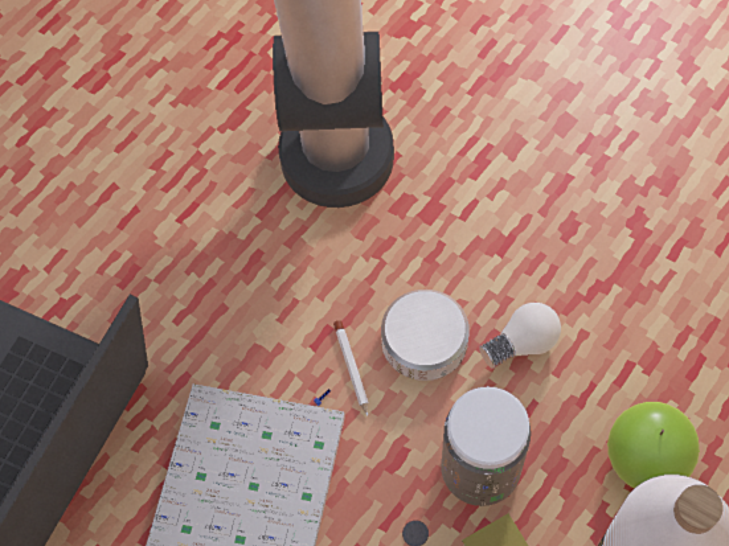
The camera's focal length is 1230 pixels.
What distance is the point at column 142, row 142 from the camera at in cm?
131.7 centimeters.
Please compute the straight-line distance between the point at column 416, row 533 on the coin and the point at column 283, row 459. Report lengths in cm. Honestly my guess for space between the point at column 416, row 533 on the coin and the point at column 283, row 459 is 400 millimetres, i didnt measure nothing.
14 centimeters.
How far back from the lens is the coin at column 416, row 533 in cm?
112.5 centimeters.
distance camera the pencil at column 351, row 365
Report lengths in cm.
119.1 centimeters.
